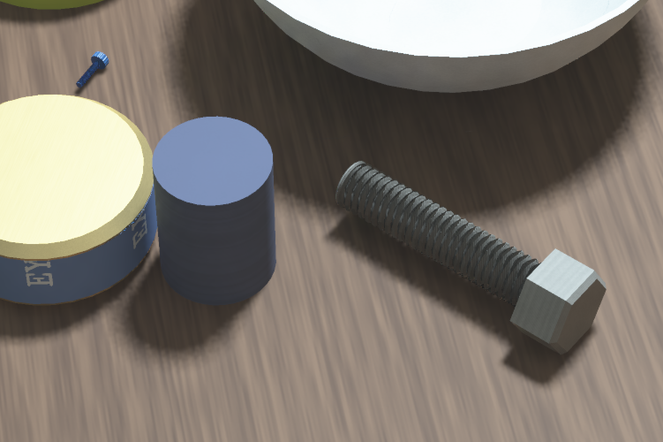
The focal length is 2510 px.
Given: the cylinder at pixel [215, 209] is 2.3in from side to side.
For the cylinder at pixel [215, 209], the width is 2.3in.
